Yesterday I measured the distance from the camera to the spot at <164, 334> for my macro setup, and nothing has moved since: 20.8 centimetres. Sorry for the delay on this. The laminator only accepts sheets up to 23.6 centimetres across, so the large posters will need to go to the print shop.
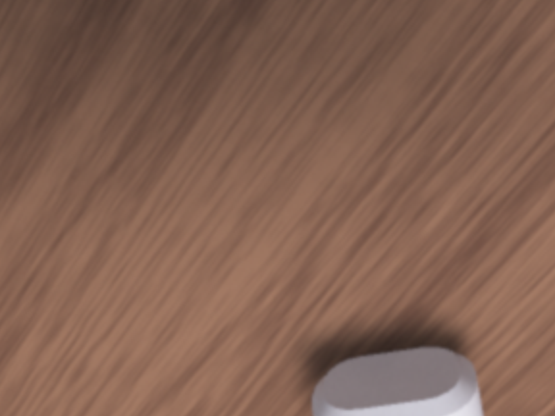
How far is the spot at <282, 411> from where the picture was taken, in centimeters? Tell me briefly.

21.5 centimetres from the camera.

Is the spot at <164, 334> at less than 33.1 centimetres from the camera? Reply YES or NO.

YES

